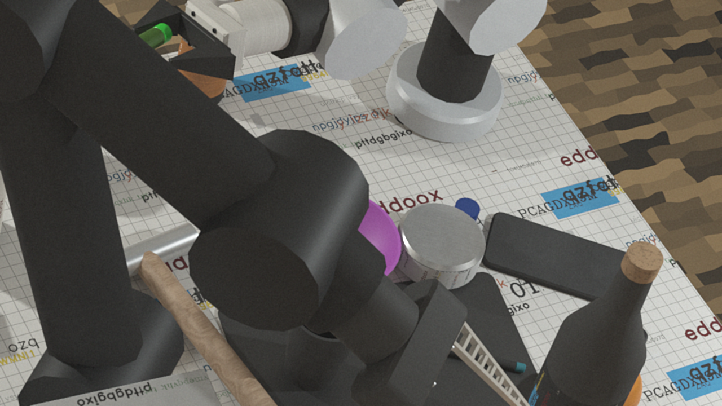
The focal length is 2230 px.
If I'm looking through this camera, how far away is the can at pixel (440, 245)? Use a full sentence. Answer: The can at pixel (440, 245) is at a depth of 2.09 m.
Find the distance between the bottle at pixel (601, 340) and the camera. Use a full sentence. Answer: The bottle at pixel (601, 340) is at a depth of 1.81 m.
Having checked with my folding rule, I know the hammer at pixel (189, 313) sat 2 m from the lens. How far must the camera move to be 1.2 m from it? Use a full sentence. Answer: That comes to 0.8 m.
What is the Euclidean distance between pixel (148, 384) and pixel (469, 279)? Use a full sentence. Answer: As the crow flies, pixel (148, 384) to pixel (469, 279) is 0.6 m.
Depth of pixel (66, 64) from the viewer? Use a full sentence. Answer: Pixel (66, 64) has a depth from the camera of 1.5 m.
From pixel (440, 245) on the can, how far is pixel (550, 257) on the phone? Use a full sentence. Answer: The distance from pixel (440, 245) on the can to pixel (550, 257) on the phone is 0.13 m.
